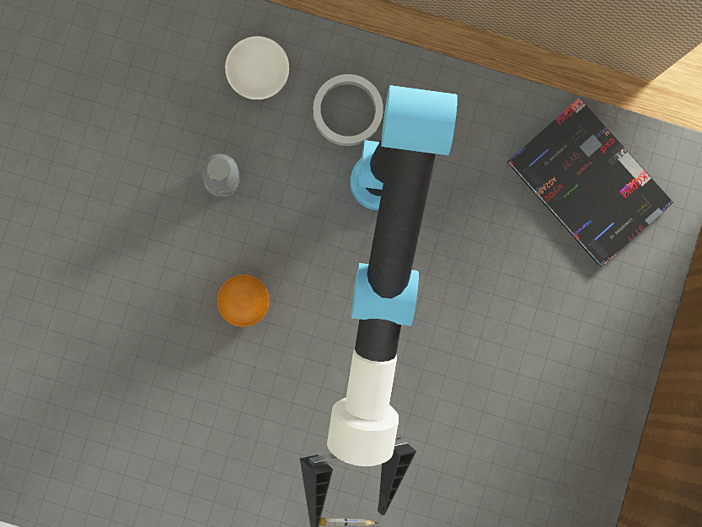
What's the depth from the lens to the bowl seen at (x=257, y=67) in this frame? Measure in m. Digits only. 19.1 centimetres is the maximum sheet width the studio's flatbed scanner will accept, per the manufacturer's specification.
2.18
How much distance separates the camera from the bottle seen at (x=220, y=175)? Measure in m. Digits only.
2.05
